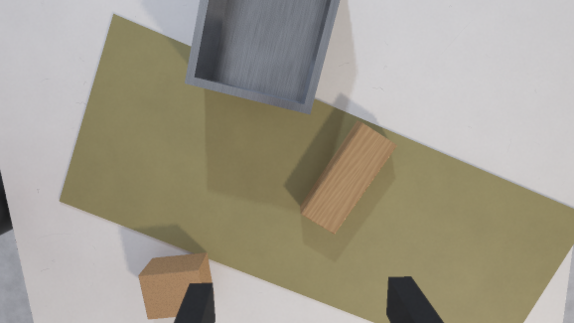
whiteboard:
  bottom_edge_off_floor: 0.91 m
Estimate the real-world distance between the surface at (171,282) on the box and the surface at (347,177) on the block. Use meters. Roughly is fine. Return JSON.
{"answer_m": 0.24}
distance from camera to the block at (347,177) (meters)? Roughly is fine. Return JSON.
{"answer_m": 0.39}
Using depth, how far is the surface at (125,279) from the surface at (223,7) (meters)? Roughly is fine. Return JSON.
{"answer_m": 0.36}
